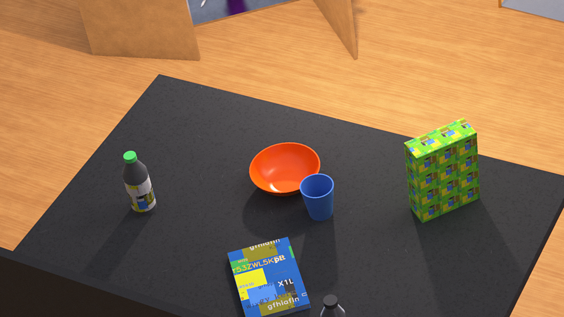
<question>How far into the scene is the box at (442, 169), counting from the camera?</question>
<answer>Approx. 3.13 metres.</answer>
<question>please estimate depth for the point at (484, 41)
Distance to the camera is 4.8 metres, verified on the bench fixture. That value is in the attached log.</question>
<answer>4.8 metres.</answer>
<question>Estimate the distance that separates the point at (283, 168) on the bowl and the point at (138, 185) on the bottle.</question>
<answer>Approx. 0.37 metres.</answer>
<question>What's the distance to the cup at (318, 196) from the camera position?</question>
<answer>Approx. 3.28 metres.</answer>
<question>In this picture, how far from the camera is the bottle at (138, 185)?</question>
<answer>Approx. 3.27 metres.</answer>
